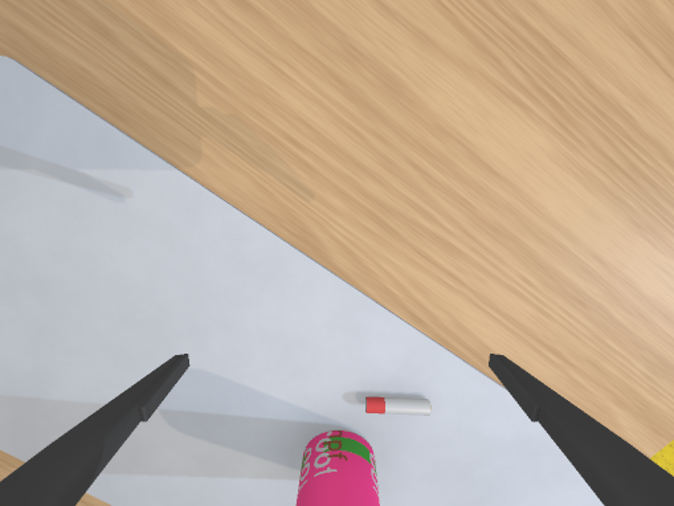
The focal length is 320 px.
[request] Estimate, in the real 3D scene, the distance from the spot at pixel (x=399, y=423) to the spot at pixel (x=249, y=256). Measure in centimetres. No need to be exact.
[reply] 16
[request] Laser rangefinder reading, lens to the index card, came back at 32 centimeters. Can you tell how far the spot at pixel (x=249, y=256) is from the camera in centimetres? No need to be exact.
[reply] 20
